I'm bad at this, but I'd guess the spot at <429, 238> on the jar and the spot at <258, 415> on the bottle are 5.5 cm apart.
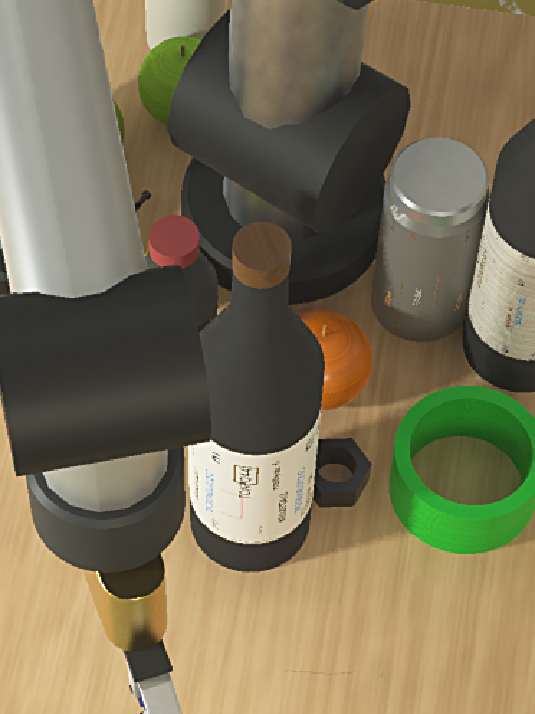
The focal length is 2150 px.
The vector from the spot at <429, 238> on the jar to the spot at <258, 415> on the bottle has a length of 20.7 cm.
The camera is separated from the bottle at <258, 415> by 117.7 cm.
